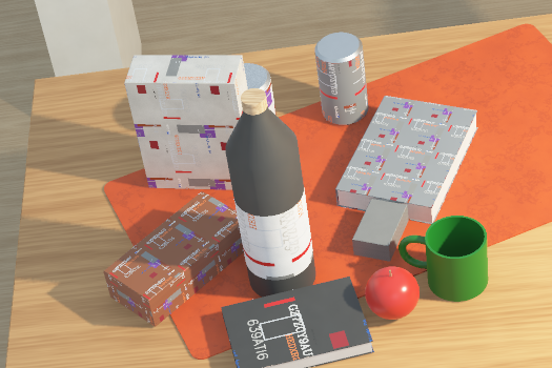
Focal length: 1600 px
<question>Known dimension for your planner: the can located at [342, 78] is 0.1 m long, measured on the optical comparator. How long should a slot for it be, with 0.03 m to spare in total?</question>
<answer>0.13 m</answer>
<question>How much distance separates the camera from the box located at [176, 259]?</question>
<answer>1.57 m</answer>
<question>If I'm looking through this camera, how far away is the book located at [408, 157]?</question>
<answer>1.63 m</answer>
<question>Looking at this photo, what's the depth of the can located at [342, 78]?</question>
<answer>1.67 m</answer>
